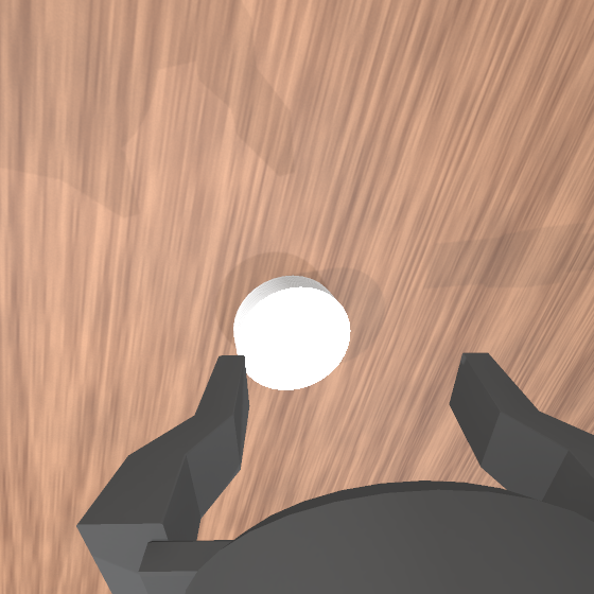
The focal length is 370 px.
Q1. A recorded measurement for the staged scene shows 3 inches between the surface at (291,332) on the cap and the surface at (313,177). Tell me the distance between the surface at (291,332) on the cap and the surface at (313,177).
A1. 3 inches

